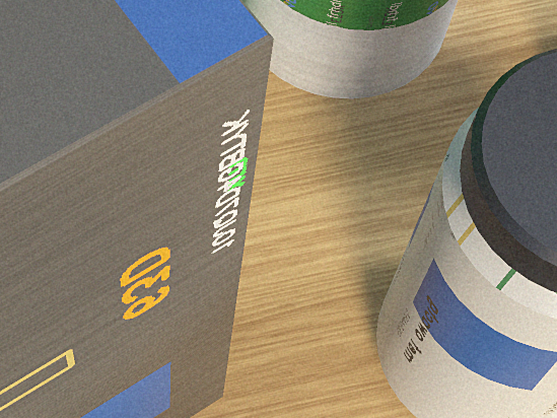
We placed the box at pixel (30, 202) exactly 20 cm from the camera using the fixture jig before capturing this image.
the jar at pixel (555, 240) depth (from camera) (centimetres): 27
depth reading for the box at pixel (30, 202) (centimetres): 20
